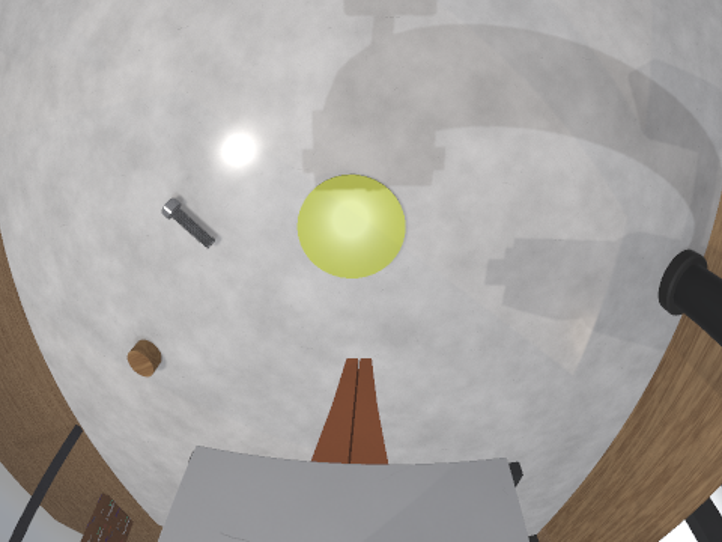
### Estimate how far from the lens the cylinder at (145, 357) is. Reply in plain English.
Along the camera's viewing axis, the cylinder at (145, 357) is 13 inches out.

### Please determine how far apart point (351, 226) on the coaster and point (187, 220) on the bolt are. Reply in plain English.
The vector from point (351, 226) on the coaster to point (187, 220) on the bolt has a length of 5.8 inches.

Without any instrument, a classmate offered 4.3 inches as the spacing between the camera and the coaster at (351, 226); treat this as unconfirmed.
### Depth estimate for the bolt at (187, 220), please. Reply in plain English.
The range from the camera to the bolt at (187, 220) is 11 inches.

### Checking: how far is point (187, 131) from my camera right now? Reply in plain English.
The depth of point (187, 131) is 10.2 inches.

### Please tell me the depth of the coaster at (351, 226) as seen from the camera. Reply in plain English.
The distance between the lens and the coaster at (351, 226) is 11.4 inches.

